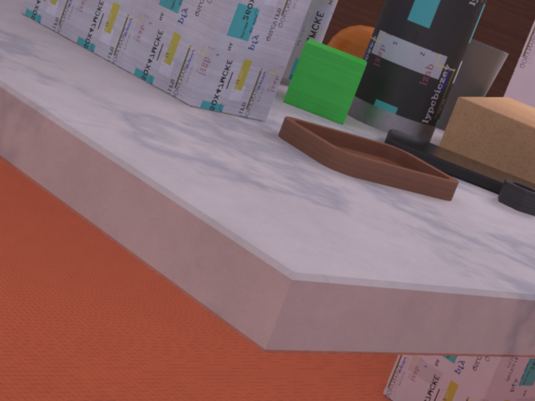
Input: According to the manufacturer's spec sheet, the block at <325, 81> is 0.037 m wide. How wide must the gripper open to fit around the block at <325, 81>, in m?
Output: 0.037 m.
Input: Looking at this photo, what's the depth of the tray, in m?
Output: About 0.546 m.
